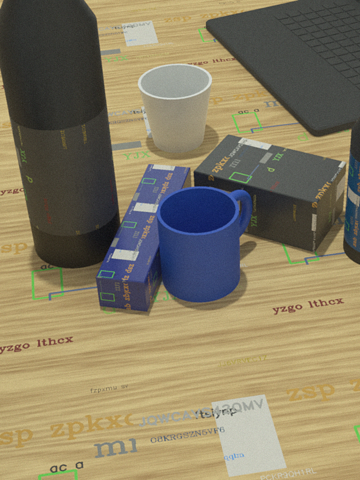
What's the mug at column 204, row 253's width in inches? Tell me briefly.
The mug at column 204, row 253 measures 2.8 in across.

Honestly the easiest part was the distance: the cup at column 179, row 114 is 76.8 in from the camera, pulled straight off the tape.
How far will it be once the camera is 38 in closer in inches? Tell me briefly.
That comes to 38.8 in.

